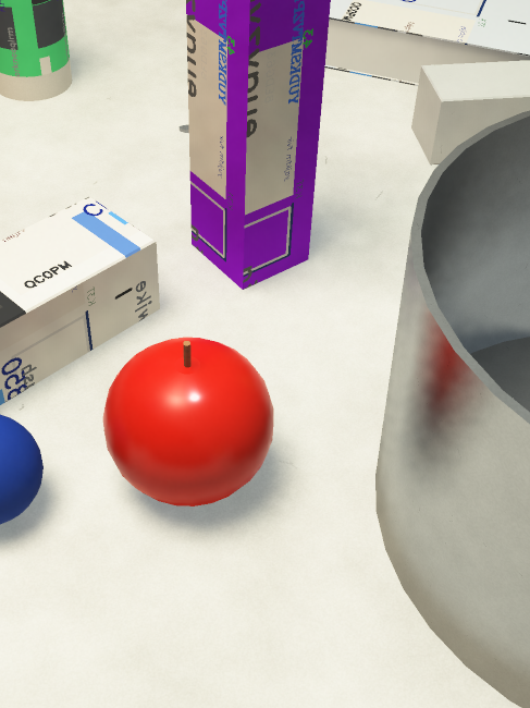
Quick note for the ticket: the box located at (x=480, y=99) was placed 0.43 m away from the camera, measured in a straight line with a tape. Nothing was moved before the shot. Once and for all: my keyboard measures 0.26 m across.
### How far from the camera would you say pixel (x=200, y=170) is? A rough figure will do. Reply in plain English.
The camera is 0.37 m from pixel (x=200, y=170).

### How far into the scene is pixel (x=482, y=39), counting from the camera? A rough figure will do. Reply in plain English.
The camera is 0.48 m from pixel (x=482, y=39).

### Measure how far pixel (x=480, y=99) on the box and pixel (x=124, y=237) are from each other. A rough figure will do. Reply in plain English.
Straight line: 0.18 m.

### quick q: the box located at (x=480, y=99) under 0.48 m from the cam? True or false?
true

